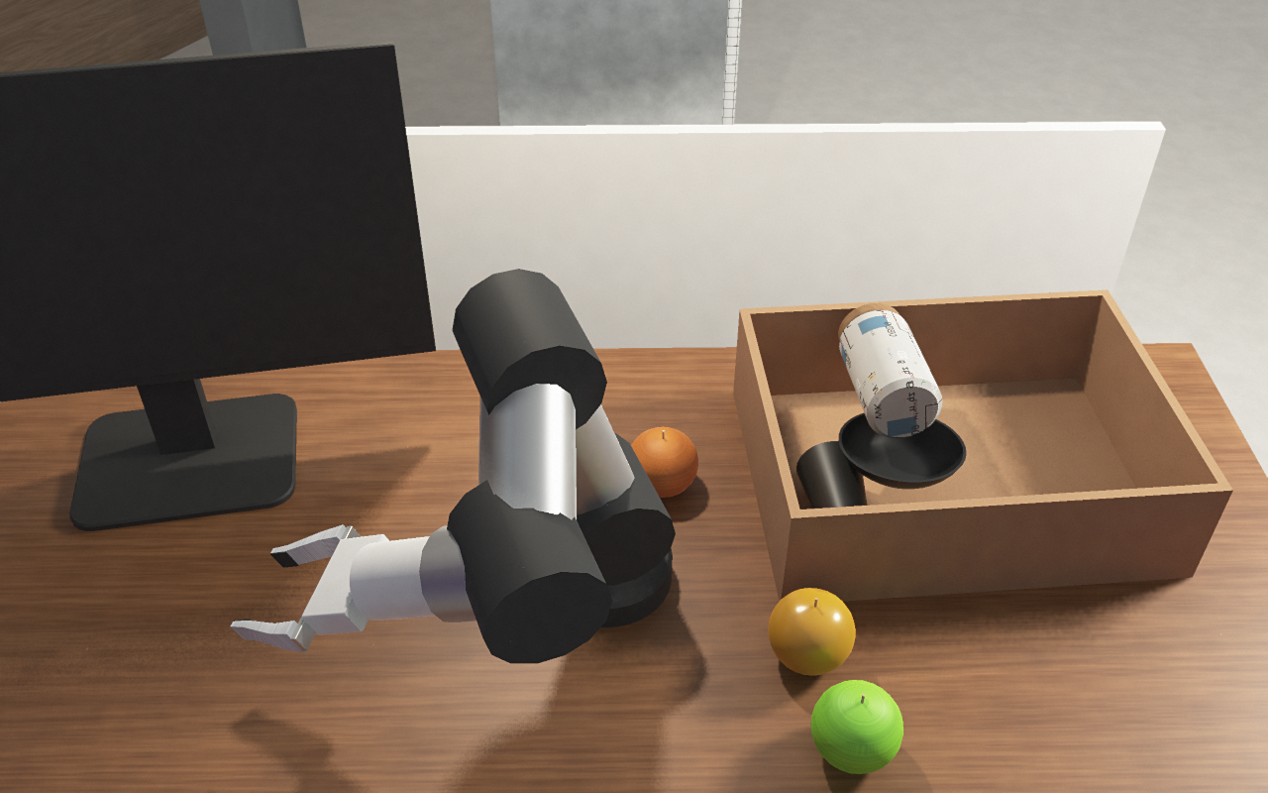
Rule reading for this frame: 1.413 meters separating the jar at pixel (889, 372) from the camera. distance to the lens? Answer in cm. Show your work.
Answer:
Distance from the camera ~ 141.3 cm (your figure)
There's nothing to calculate: the depth is 141.3 cm.
